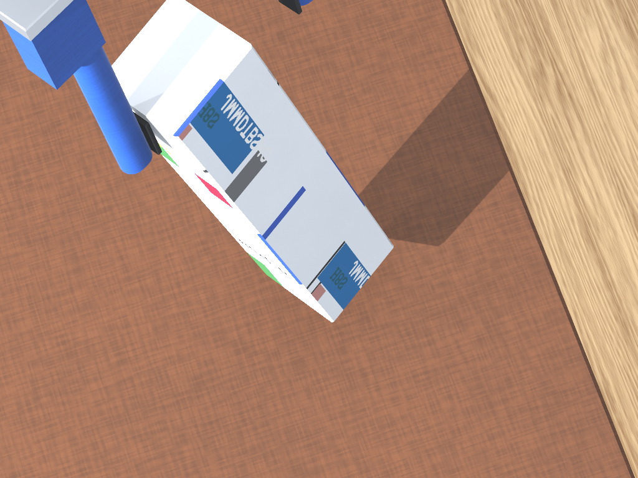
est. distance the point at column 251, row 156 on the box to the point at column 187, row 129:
4.6 centimetres.
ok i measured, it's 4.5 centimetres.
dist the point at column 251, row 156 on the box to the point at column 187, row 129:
4.5 centimetres.
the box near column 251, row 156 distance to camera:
75.5 centimetres.
